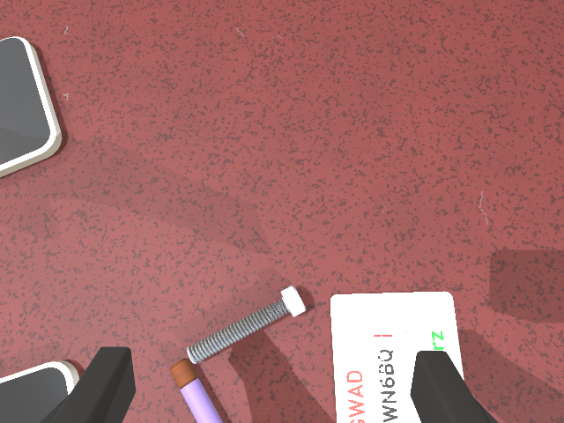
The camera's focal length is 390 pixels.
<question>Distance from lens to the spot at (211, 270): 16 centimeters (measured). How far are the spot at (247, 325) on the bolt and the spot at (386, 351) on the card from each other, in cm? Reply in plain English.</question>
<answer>It comes to 5.3 centimeters.</answer>
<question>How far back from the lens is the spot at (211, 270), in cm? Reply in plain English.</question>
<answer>The camera is 16 centimeters from the spot at (211, 270).</answer>
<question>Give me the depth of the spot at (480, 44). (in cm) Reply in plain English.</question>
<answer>It's 18.1 centimeters away.</answer>
